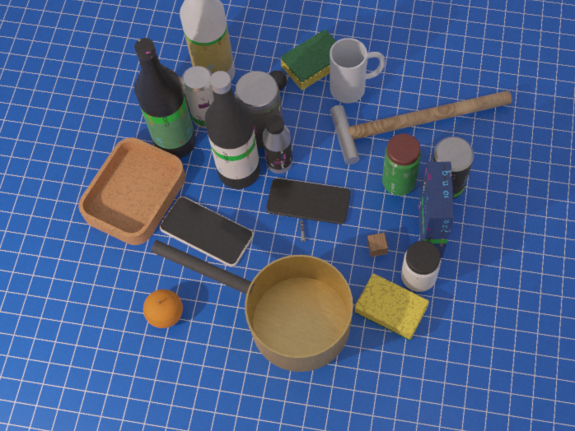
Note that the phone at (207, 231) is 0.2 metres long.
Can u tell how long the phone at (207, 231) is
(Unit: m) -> 0.2 metres
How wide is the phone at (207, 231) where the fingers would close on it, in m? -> approx. 0.1 metres
